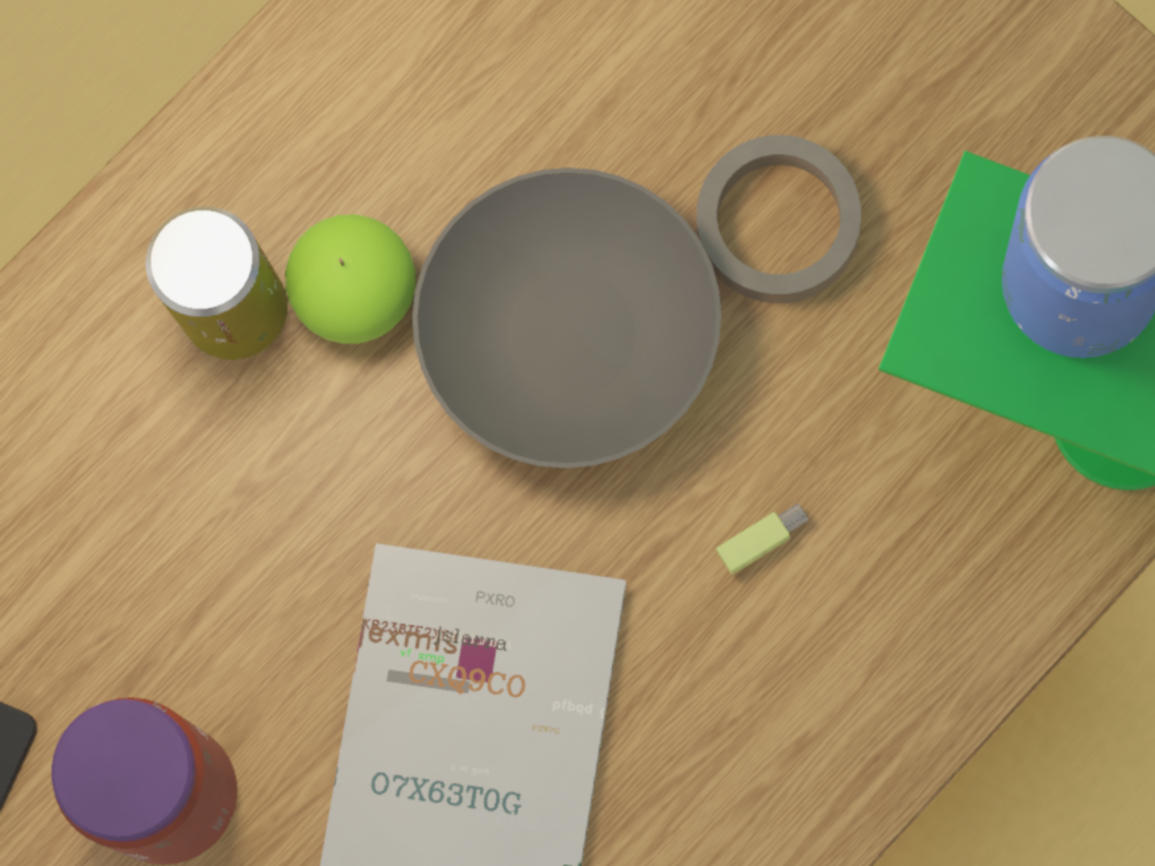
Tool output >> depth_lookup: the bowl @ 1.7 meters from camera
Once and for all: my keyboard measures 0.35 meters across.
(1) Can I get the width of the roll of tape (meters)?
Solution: 0.08
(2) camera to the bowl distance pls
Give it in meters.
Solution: 1.7
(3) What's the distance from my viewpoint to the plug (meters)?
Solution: 1.67
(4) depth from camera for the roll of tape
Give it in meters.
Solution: 1.7
